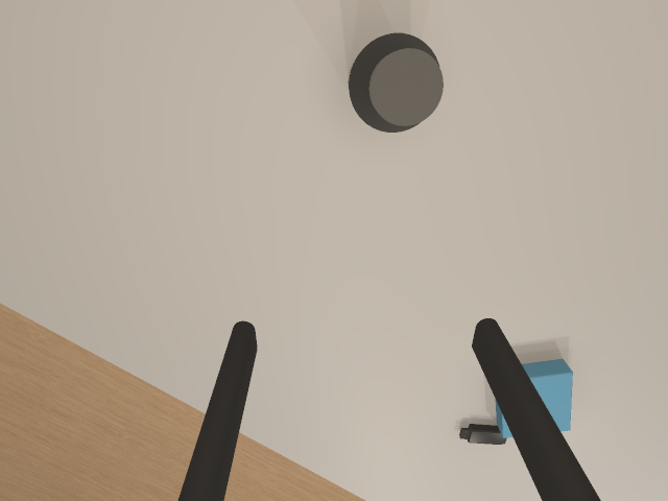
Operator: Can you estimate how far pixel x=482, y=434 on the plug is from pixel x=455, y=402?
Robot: Around 48 mm.
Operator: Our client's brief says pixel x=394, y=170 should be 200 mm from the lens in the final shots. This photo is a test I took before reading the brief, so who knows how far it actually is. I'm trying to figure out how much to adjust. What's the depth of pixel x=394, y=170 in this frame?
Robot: It's about 333 mm away.
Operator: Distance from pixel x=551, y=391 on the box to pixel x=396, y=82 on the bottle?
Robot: About 364 mm, straight-line.
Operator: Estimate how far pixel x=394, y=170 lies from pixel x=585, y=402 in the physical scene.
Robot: About 329 mm apart.
